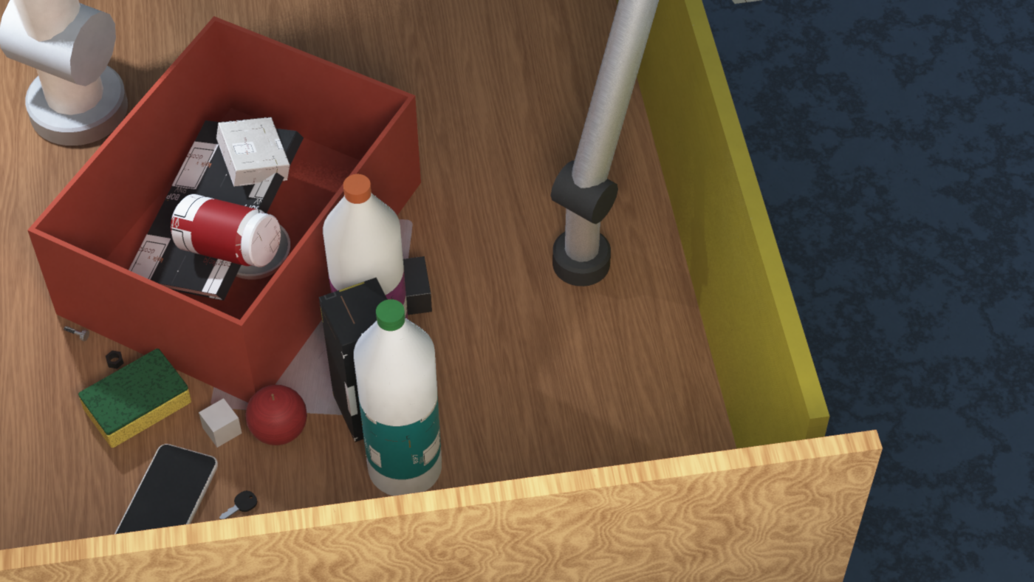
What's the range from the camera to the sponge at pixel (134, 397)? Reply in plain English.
Close to 2.21m.

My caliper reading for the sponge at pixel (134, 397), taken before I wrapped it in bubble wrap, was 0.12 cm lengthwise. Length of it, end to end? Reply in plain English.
That 0.12 cm doesn't fit this picture. I'd estimate 0.12m.

